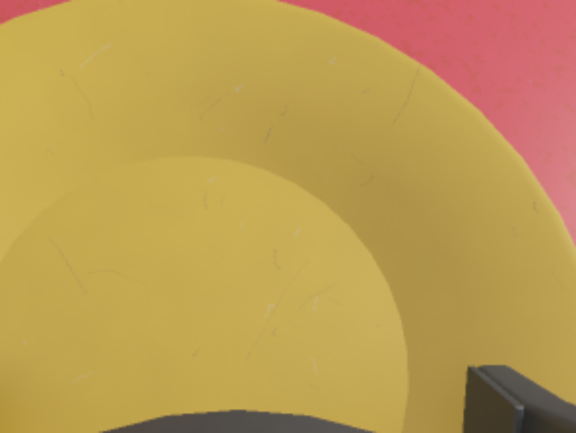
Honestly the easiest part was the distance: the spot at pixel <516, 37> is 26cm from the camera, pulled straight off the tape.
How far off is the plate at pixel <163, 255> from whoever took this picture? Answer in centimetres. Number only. 19.1
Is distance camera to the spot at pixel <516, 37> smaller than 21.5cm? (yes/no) No
